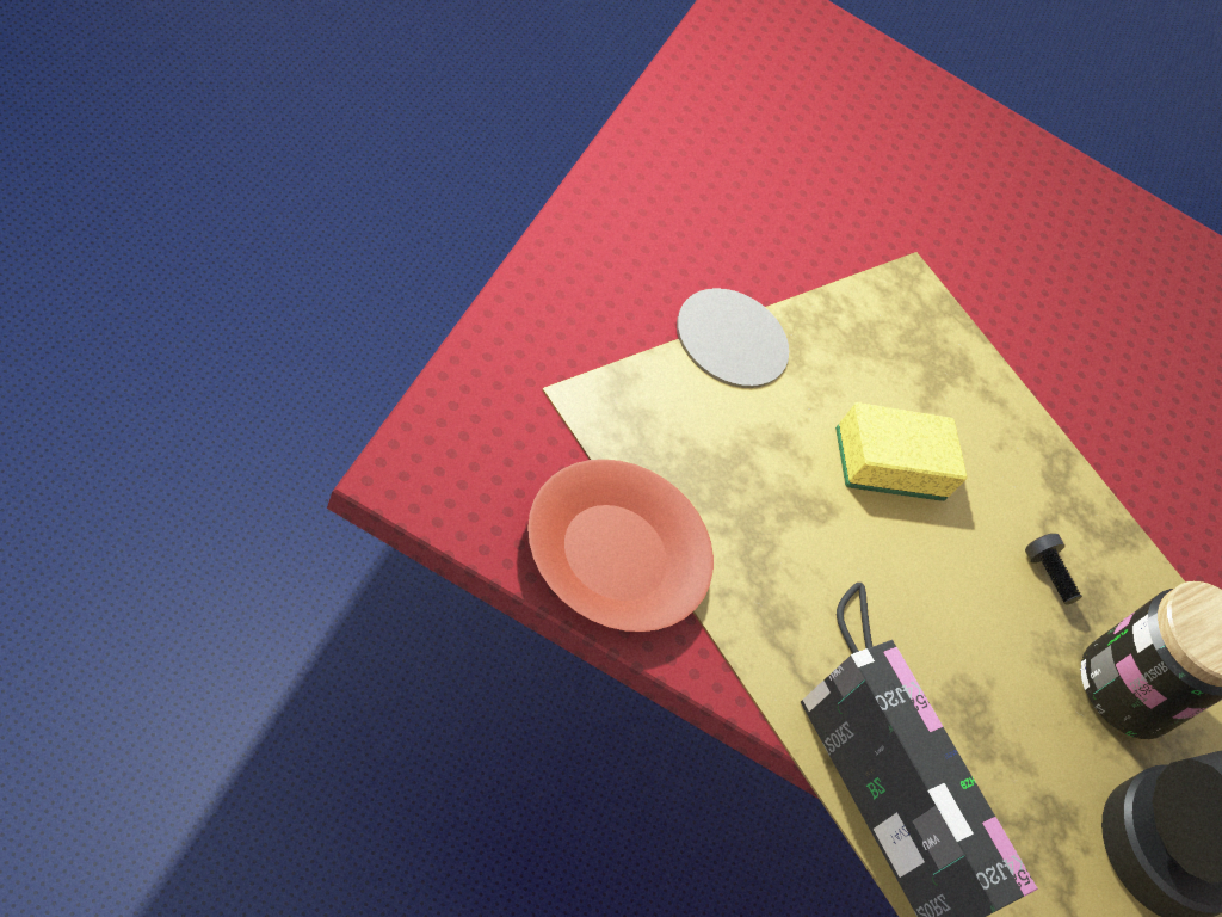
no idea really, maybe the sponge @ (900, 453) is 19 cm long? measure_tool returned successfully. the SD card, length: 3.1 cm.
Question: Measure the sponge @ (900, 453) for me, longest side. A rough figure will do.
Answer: 10 cm.

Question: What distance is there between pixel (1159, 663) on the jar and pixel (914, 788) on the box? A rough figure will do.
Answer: 24 cm.

